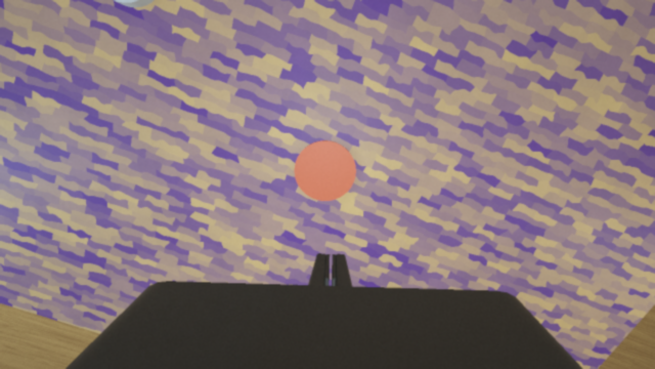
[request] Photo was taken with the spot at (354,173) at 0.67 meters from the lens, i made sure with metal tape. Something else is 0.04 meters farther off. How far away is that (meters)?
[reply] 0.71 meters
